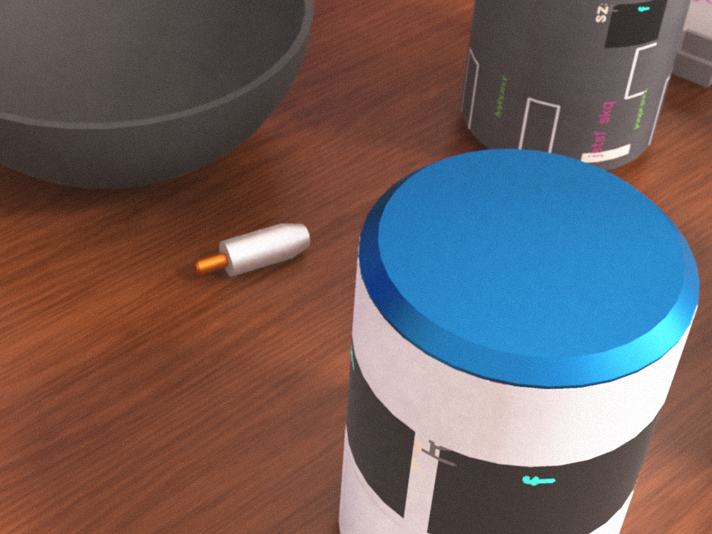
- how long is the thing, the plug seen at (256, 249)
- 4 cm
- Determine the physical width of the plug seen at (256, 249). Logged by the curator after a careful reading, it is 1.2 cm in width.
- 1.2 cm
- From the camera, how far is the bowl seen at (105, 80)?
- 48.2 cm
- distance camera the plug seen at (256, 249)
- 40.6 cm
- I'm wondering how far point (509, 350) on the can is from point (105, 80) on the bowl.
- 28 cm
